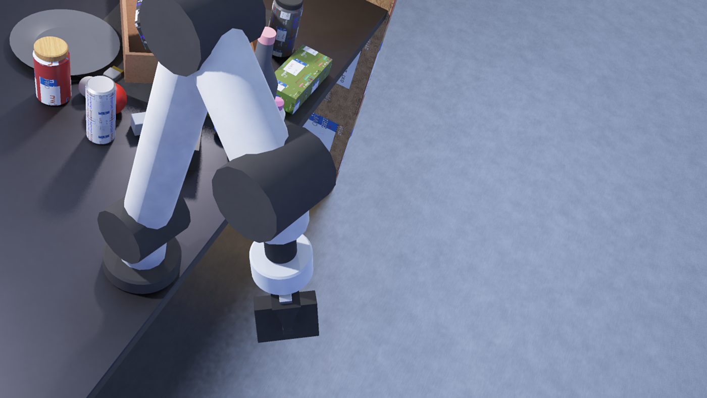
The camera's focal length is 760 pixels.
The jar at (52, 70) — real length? 13.5 cm
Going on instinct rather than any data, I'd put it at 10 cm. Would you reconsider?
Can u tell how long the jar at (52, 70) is 13.5 cm
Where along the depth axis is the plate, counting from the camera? 165.7 cm
